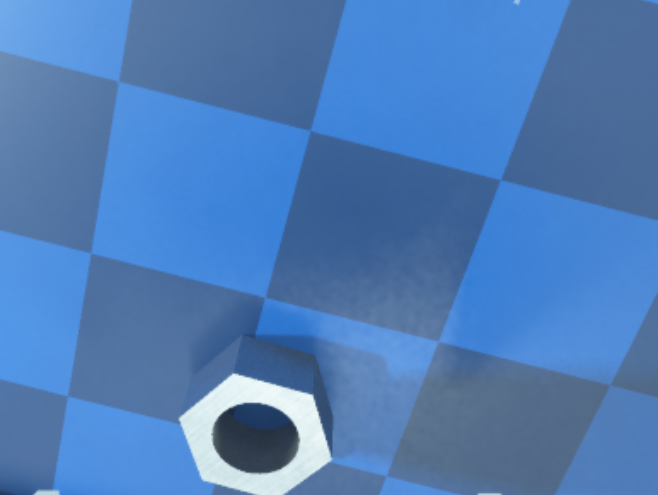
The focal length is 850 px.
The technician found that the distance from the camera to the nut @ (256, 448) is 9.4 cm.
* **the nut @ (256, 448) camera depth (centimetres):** 9.4
